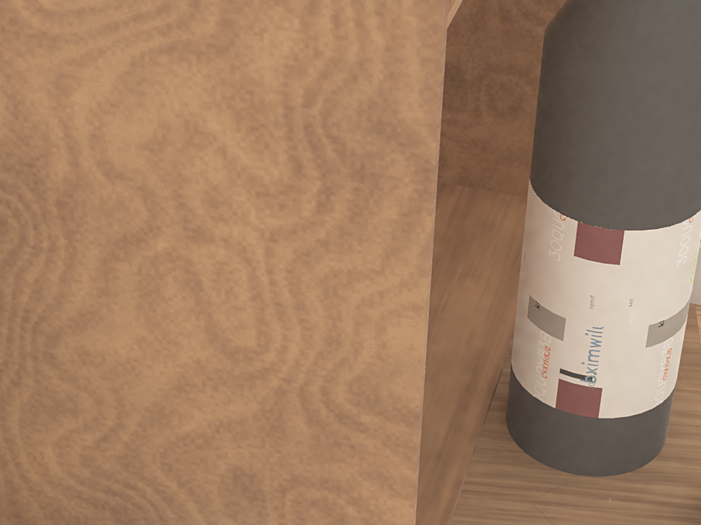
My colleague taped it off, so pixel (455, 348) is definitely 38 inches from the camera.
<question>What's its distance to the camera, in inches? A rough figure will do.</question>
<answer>38 inches</answer>
